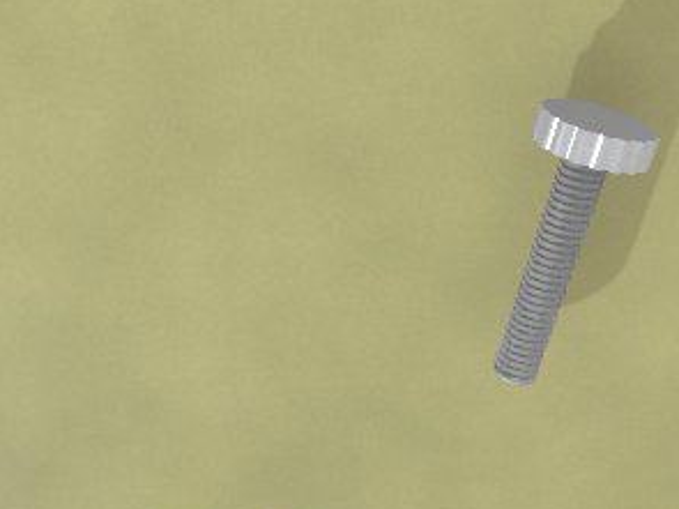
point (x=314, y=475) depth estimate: 0.213 m
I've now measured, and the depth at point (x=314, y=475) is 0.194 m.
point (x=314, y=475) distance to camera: 0.194 m
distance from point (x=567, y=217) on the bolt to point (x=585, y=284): 0.022 m
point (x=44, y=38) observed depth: 0.161 m
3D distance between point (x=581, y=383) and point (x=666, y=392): 0.015 m
